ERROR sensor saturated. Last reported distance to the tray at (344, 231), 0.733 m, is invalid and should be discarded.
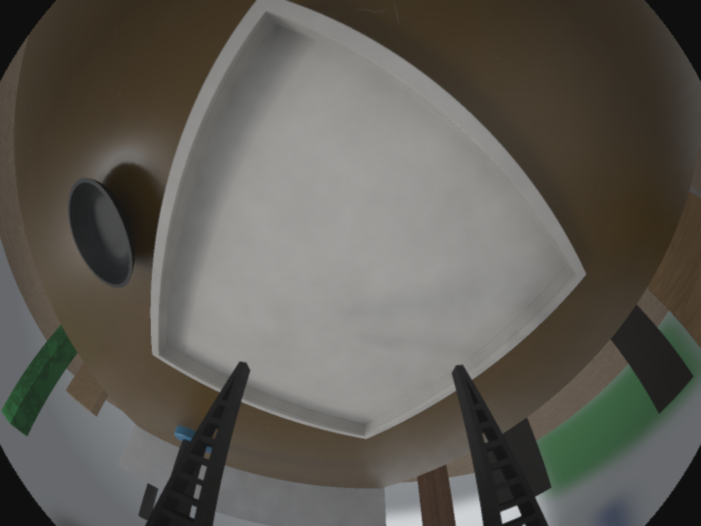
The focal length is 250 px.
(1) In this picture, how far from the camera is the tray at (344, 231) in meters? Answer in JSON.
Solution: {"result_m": 0.116}
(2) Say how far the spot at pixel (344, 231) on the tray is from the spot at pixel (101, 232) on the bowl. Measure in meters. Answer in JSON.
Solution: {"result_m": 0.179}
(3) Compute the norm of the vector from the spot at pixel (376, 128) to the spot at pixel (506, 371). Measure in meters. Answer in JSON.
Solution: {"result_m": 0.236}
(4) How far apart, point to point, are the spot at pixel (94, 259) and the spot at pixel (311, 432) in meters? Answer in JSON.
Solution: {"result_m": 0.291}
